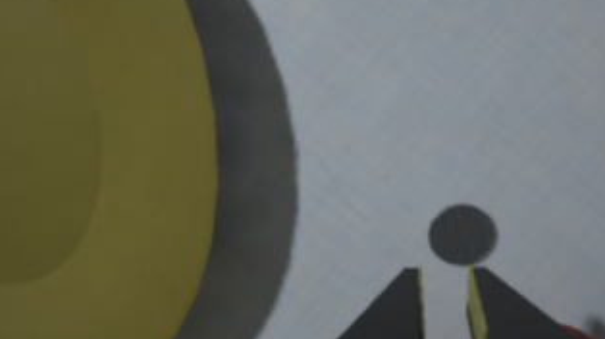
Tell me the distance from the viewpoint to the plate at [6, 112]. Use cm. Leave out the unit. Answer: 22.5
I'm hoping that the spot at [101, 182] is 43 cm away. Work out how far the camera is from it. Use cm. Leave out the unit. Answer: 22.5
